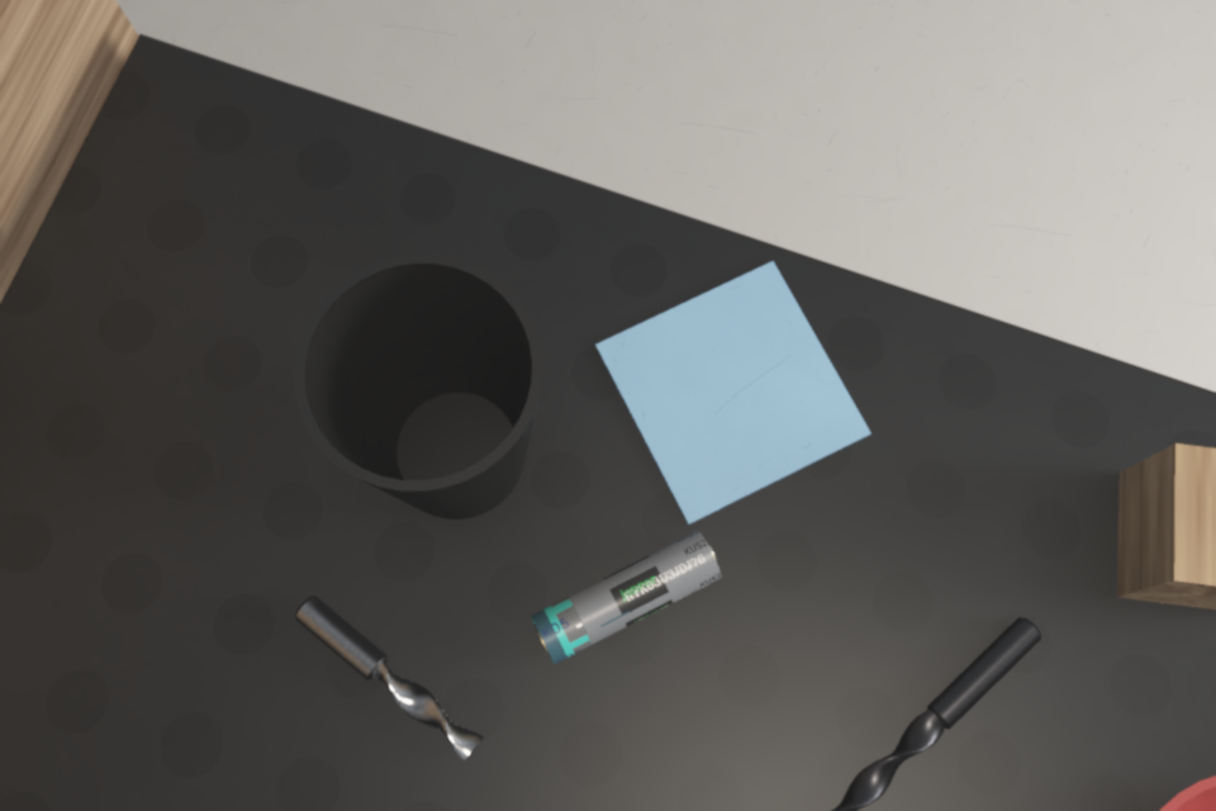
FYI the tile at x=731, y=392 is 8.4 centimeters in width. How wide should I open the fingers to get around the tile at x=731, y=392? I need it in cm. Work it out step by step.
Physical size = 8.4 cm (as stated)
Answer: 8.4 cm
